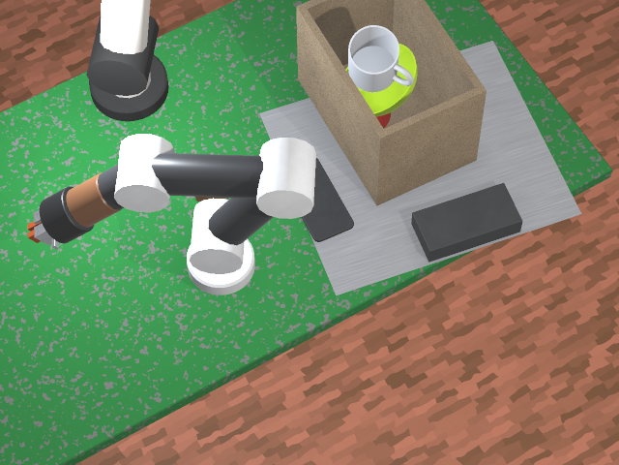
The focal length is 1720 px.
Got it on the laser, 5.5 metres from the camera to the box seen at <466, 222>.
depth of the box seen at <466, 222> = 5.5 metres.
